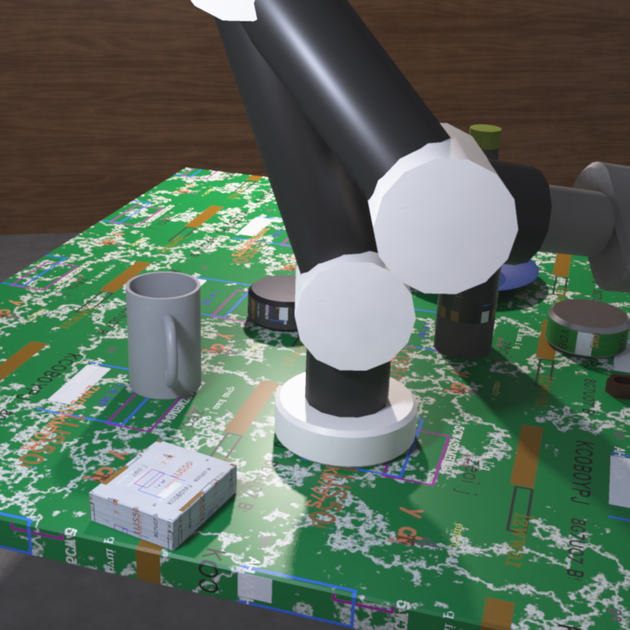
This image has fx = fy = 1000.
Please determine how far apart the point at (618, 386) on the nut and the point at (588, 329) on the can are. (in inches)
3.5
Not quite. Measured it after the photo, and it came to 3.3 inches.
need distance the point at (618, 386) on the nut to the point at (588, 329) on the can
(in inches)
3.3
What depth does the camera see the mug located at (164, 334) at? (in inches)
33.3
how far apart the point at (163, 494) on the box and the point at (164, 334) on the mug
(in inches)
7.3
